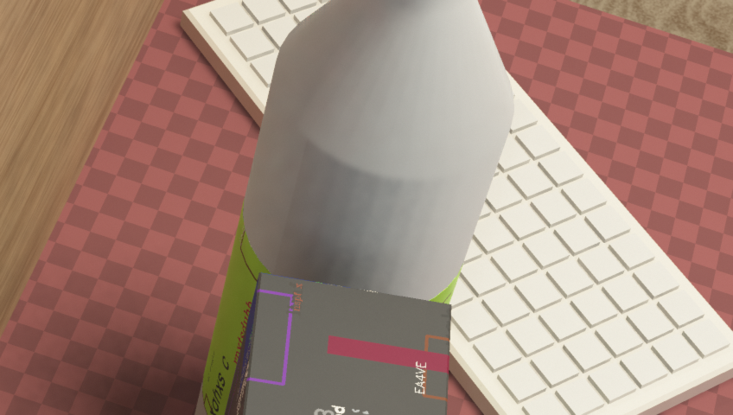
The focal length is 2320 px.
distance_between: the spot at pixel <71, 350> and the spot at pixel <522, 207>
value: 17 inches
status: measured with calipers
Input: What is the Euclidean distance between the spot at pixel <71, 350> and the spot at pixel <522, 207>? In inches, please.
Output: Based on your figure, 17 inches.
